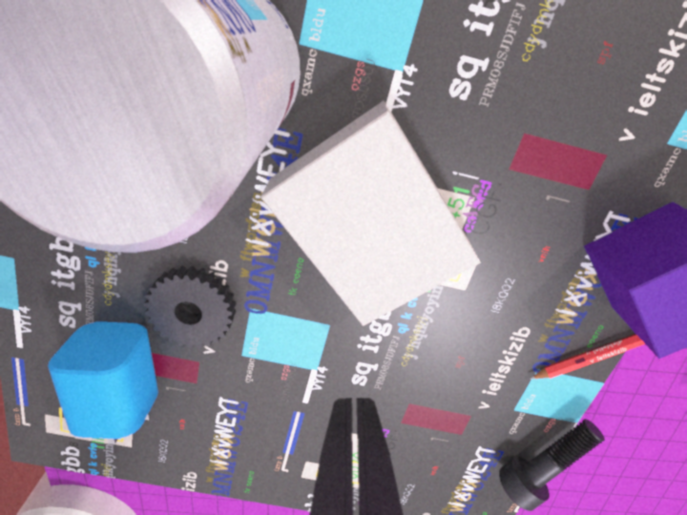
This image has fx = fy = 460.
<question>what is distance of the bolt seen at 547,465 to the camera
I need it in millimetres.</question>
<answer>288 millimetres</answer>
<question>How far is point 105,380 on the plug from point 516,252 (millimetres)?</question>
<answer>221 millimetres</answer>
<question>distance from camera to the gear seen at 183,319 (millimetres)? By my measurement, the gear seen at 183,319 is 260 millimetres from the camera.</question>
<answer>260 millimetres</answer>
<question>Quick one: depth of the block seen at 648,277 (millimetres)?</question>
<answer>203 millimetres</answer>
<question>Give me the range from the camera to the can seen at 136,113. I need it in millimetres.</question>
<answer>95 millimetres</answer>
